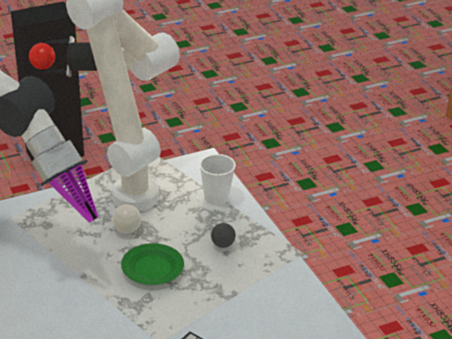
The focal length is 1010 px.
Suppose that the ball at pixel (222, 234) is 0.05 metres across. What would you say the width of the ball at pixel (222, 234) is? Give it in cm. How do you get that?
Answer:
True span ≈ 5.0 cm, as given
There's nothing to calculate: the width is 5.0 cm.
